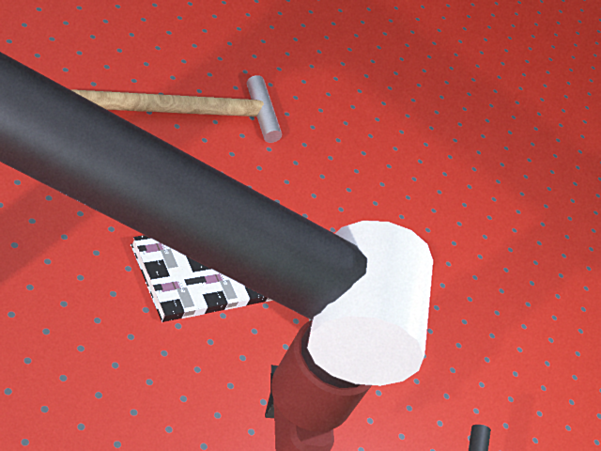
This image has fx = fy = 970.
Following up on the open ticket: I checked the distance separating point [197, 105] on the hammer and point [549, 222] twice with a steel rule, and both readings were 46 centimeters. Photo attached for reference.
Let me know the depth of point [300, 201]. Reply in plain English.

The depth of point [300, 201] is 107.9 centimeters.

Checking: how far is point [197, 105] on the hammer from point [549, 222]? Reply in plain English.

The Euclidean distance from point [197, 105] on the hammer to point [549, 222] measures 46 centimeters.

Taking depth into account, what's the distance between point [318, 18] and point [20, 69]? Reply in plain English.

As the crow flies, point [318, 18] to point [20, 69] is 86.3 centimeters.

